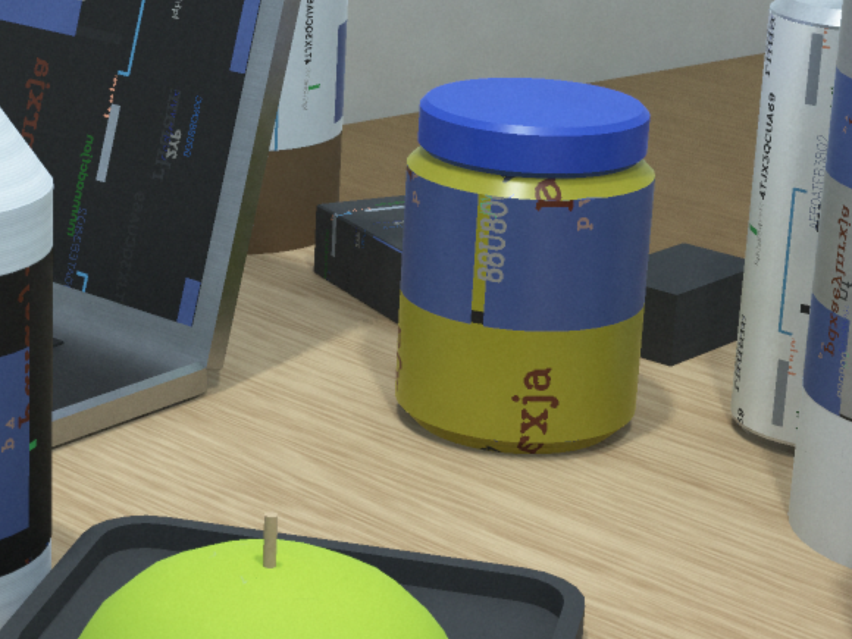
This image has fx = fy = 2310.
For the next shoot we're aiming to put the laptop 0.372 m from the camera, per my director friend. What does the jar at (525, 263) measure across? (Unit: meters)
Roughly 0.071 m

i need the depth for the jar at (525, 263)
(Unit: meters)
Roughly 0.661 m

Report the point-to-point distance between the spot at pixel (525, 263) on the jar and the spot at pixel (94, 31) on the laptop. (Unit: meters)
Roughly 0.178 m

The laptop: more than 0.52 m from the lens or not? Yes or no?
Yes

